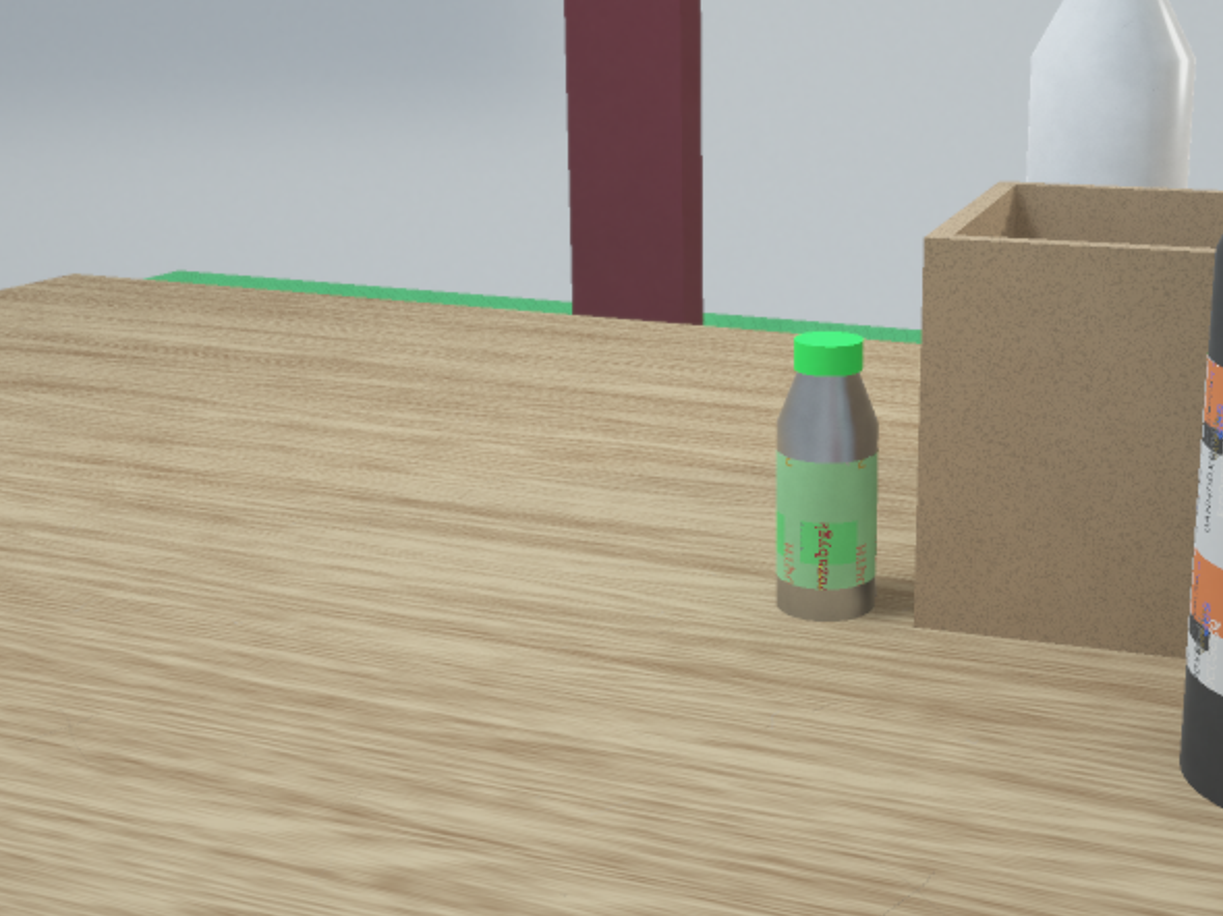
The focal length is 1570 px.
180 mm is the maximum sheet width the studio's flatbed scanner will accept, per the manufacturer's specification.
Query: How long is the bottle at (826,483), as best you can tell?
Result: 126 mm
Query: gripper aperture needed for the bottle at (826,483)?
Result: 44 mm
